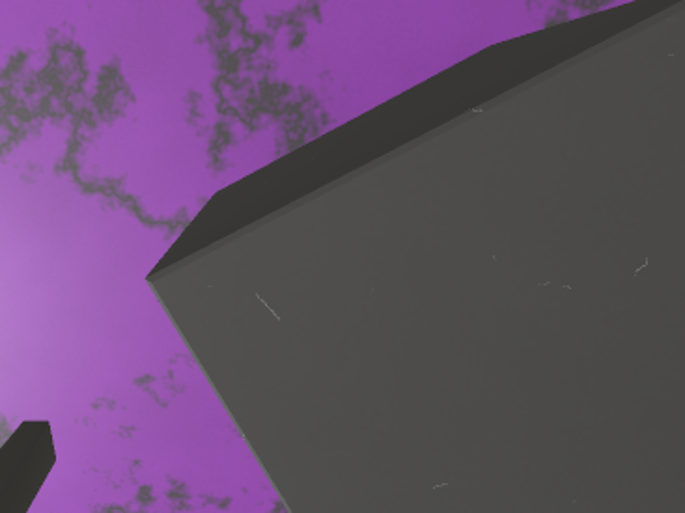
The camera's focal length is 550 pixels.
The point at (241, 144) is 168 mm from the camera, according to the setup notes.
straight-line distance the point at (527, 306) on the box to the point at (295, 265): 36 mm
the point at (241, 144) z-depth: 168 mm
